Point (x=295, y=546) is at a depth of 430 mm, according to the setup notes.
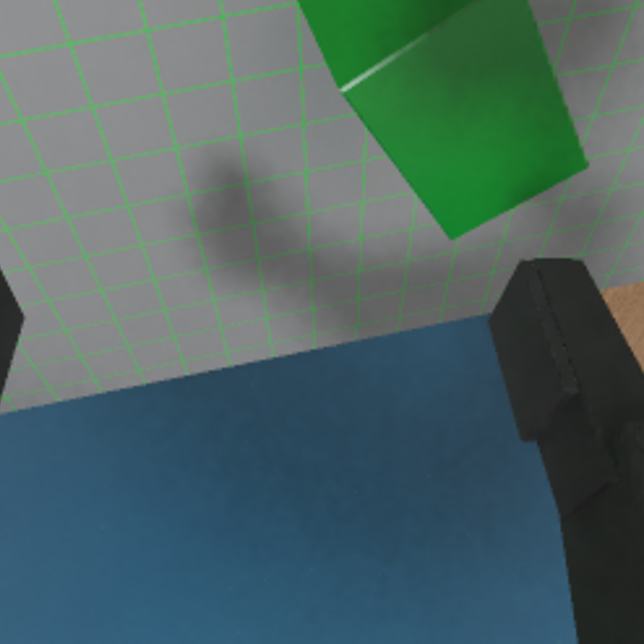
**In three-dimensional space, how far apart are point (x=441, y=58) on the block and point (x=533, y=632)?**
395 mm

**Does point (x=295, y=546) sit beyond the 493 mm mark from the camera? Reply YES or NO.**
NO

